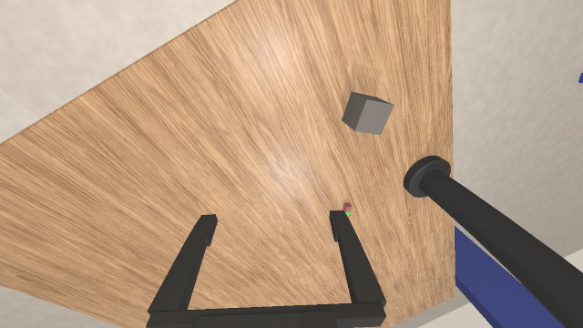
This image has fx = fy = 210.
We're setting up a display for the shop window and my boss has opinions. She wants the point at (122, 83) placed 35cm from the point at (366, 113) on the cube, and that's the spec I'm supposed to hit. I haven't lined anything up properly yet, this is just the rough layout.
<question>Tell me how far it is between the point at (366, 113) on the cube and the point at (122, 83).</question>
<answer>29.4cm</answer>
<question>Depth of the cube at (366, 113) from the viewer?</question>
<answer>28.2cm</answer>
